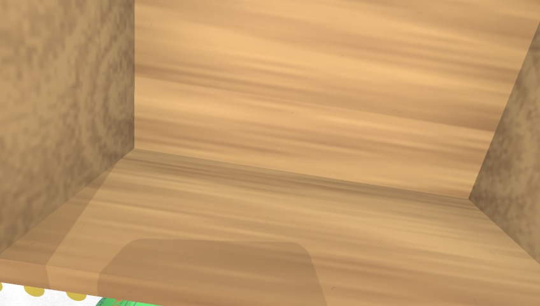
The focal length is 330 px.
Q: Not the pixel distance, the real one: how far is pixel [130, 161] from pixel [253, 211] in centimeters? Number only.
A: 5.3
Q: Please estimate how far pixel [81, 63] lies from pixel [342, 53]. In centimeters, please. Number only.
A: 8.4
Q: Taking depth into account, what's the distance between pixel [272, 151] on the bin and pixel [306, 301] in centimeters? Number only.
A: 7.1
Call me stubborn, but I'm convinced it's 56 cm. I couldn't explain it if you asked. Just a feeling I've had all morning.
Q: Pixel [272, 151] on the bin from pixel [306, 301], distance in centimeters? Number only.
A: 7.1
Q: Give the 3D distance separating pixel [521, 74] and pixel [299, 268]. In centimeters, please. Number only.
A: 10.7
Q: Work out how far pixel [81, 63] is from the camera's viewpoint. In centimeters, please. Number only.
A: 9.1
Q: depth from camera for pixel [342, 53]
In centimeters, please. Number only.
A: 12
